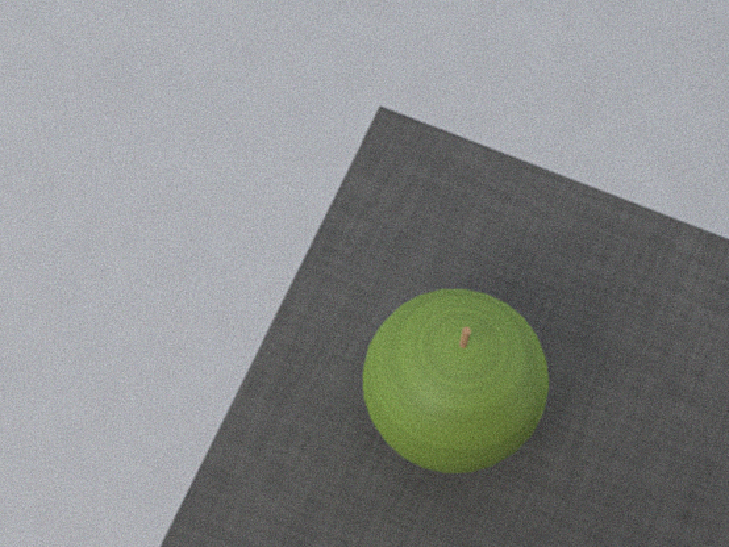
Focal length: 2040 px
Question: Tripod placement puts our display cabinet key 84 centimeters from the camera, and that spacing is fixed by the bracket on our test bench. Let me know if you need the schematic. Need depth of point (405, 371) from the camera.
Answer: 64.4 centimeters

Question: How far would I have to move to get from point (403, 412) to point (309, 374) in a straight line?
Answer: 6 centimeters

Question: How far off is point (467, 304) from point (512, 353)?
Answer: 2.2 centimeters

